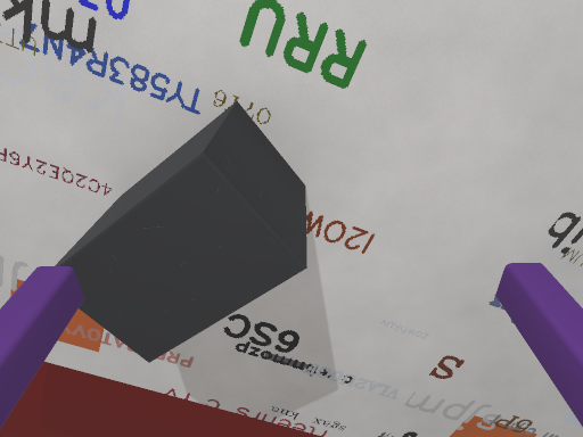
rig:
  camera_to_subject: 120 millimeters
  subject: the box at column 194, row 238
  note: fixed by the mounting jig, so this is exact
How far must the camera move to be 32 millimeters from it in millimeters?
88 millimeters

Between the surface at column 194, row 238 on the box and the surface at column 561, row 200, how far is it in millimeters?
about 167 millimeters

